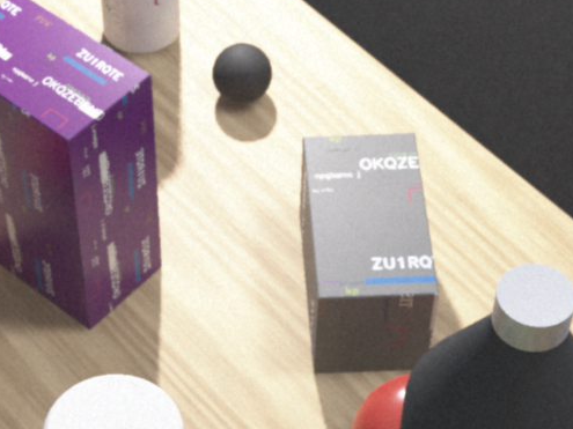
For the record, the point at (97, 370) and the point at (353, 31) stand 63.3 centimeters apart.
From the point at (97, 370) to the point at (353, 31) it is 63.3 centimeters.
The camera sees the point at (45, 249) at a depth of 99.8 centimeters.
